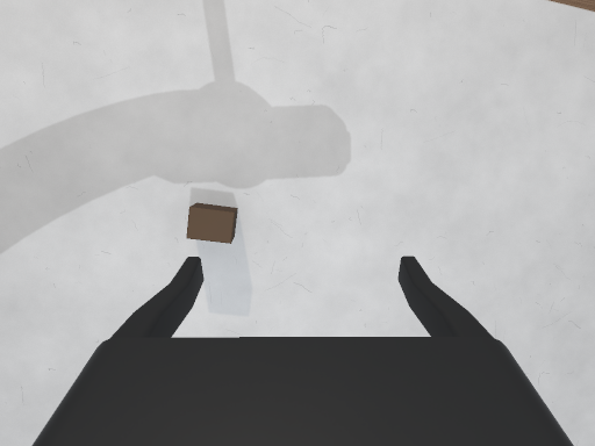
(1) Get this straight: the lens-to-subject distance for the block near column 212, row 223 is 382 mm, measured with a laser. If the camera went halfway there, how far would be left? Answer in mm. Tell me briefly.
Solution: Going by the figure you gave, it's 191 mm.
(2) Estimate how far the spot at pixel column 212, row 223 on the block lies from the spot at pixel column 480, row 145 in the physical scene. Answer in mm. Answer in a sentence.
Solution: The spot at pixel column 212, row 223 on the block and the spot at pixel column 480, row 145 are 340 mm apart.
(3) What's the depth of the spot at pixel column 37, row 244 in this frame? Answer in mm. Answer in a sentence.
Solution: The spot at pixel column 37, row 244 sits 413 mm from the camera.
